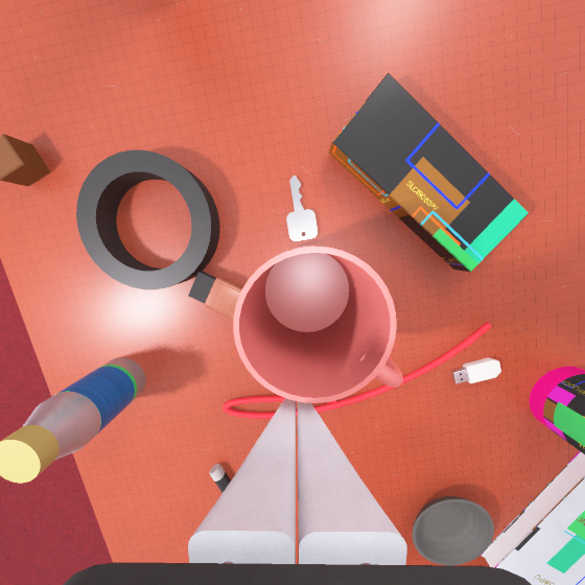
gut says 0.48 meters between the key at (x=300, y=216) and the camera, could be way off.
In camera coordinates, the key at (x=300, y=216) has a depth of 0.224 meters.
